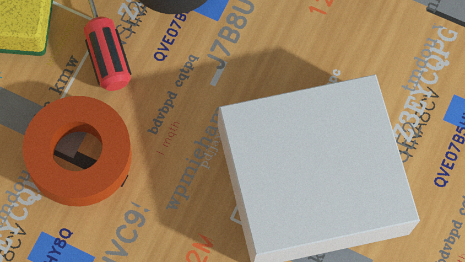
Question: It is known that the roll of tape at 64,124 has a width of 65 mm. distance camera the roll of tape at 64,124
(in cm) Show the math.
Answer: Actual size ≈ 6.5 cm (as stated)
Edges: (26, 165), (129, 136)
Apparent size = √((129 − 26)² + (165 − 136)²) = 107 px
Focal length ≈ 1120 px
Distance from the camera = focal length × actual size / apparent size = 1120 × 6.5 / 107 = 68.0 cm
